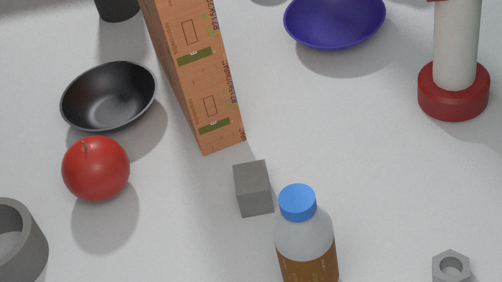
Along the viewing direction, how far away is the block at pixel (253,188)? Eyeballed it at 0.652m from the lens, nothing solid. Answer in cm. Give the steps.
Actual size ≈ 5.5 cm
Edge pixels: (247, 162), (257, 215)
Apparent size = √((257 - 247)² + (215 - 162)²) = 54 px
Focal length ≈ 730 px
Distance = focal length · actual size / apparent size = 730 · 5.5 / 54 = 74.4 cm
